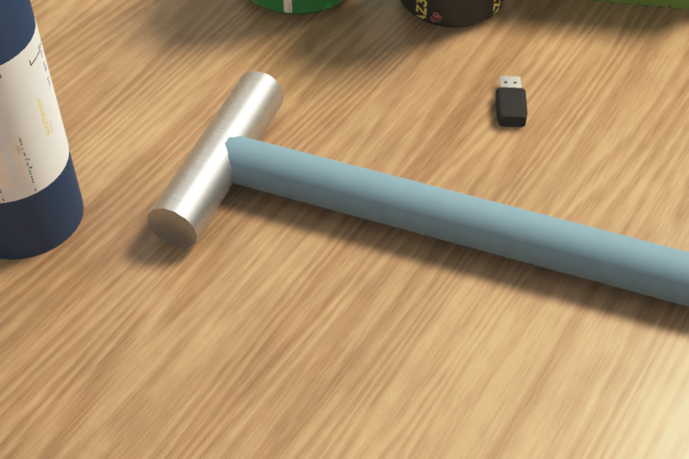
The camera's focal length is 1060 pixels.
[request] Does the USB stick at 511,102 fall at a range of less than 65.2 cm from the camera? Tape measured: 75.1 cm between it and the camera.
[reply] No.
